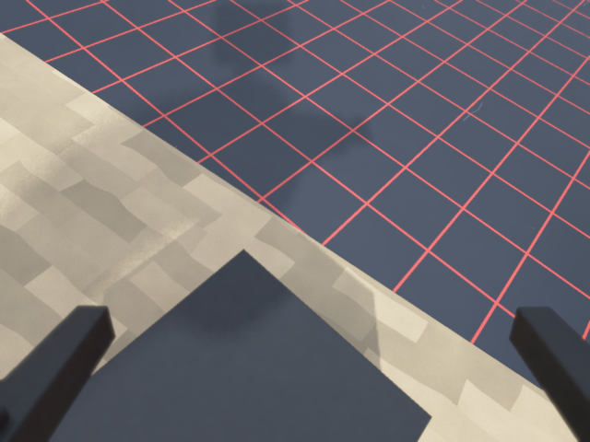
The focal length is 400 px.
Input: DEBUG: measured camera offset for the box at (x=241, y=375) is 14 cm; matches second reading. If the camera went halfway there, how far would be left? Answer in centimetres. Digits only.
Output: 7
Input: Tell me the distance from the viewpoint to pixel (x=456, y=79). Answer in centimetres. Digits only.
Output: 35.3
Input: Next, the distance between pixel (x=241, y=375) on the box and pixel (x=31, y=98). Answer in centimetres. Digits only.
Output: 24
